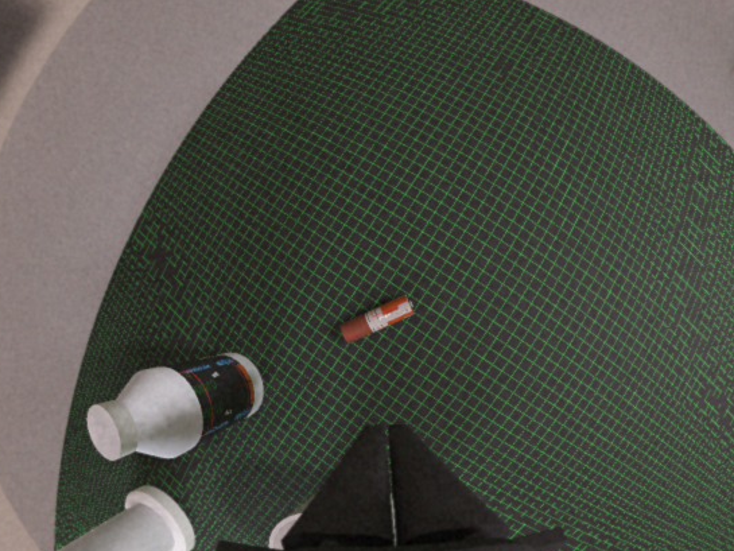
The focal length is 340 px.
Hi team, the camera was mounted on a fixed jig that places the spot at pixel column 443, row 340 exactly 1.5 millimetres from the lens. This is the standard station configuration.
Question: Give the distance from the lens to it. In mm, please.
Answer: Roughly 232 millimetres. The 1.5 millimetres figure must have the wrong number or unit.

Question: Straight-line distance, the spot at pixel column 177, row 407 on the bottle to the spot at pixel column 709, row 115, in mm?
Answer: roughly 2138 millimetres

